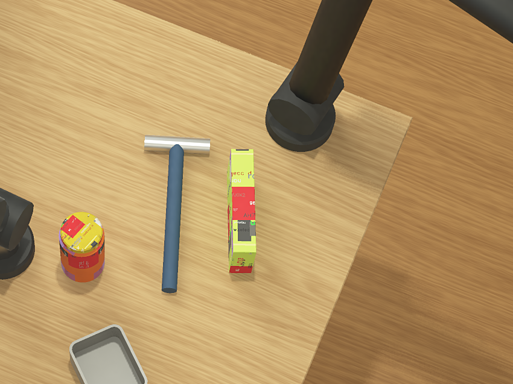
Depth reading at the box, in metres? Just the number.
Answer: 2.32
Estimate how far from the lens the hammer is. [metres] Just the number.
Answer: 2.41
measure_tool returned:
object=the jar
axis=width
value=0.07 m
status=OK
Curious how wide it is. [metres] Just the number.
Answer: 0.07
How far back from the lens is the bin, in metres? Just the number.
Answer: 2.36
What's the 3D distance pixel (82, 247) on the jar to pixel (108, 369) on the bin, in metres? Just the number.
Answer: 0.22
